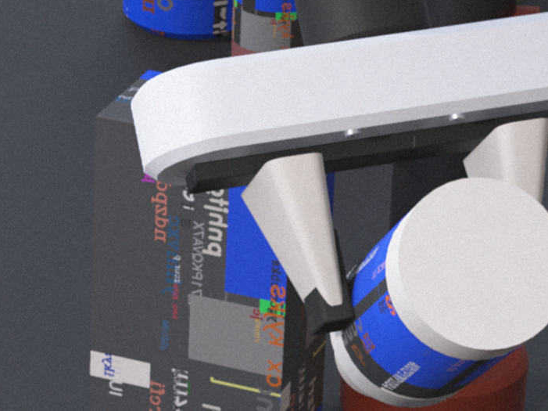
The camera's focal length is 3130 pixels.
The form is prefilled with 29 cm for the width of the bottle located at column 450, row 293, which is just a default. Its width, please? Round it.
5 cm
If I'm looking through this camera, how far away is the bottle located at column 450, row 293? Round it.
90 cm
